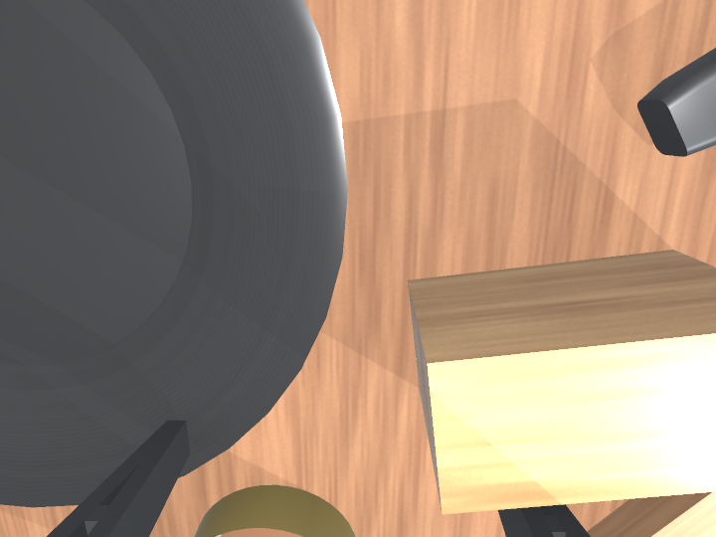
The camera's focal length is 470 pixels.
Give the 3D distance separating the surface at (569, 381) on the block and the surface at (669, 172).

Around 6.1 centimeters.

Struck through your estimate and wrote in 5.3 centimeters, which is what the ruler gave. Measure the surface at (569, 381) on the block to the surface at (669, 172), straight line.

Based on your figure, 5.3 centimeters.

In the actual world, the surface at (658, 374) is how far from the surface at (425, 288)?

Straight line: 4.1 centimeters.

